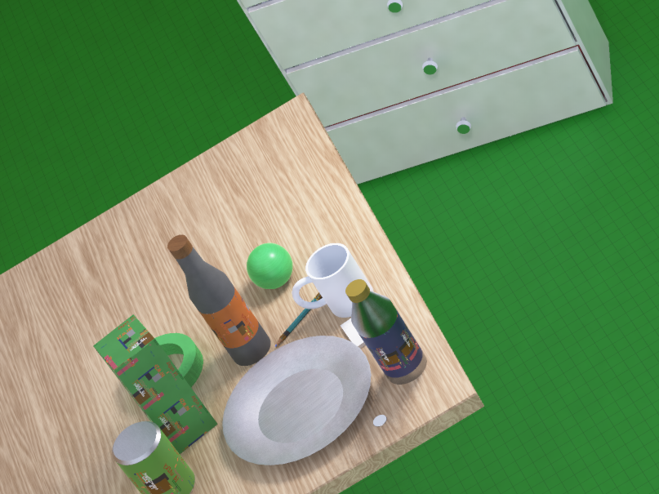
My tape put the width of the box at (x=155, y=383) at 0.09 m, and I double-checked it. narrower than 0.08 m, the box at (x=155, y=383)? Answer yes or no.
no
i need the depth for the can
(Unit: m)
4.34
